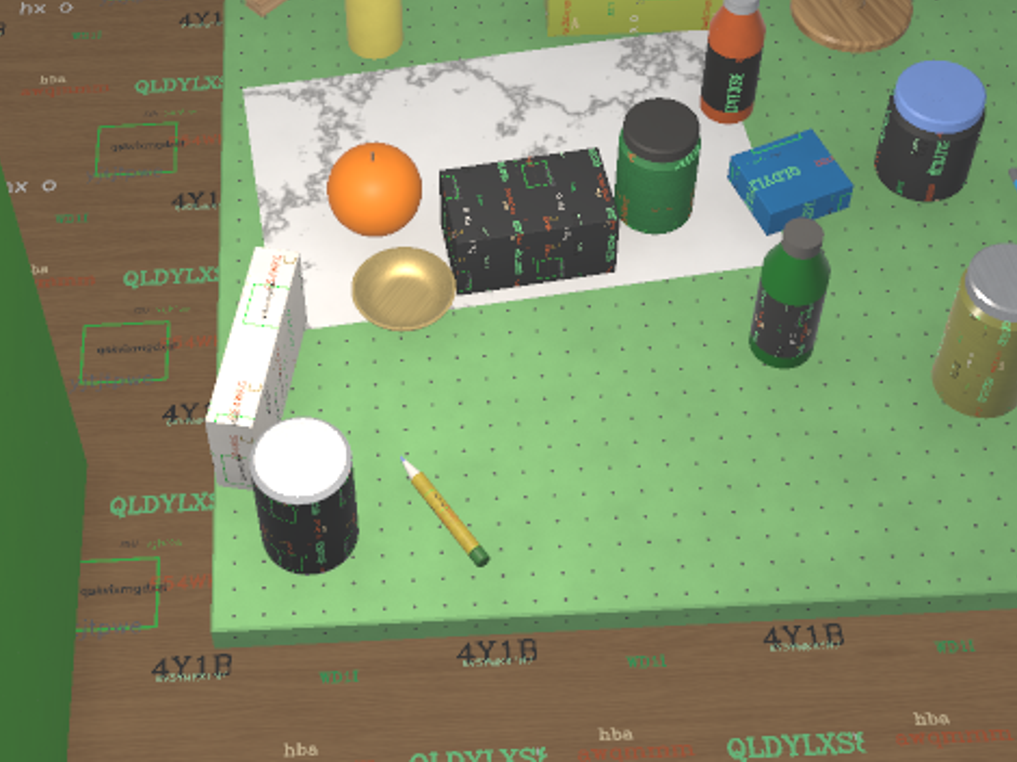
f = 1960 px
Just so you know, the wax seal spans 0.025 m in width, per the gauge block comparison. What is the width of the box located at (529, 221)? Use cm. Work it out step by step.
Depth ≈ 158.4 cm
Edges: (444, 233), (616, 207)
Apparent size = √((616 - 444)² + (233 - 207)²) = 174 px
Physical size = depth · apparent size / focal length = 158.4 · 174 / 1960 = 14.1 cm
